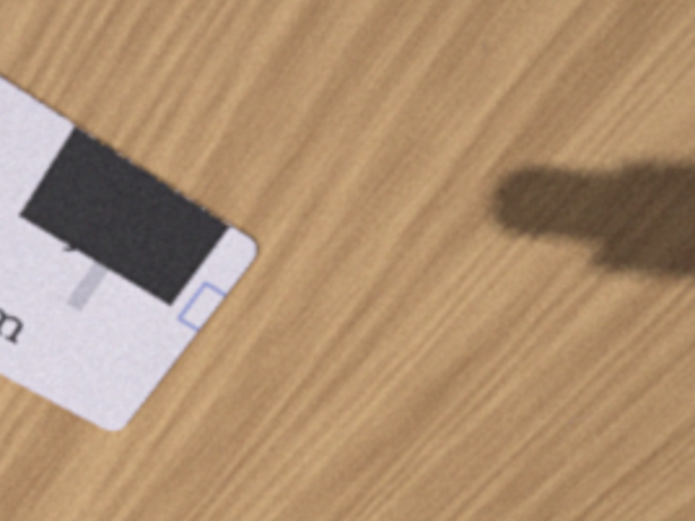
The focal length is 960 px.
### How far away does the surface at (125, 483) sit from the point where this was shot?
Close to 20.8 cm.

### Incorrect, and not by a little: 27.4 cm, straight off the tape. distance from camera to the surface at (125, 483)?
The stated value is 27.4 cm.

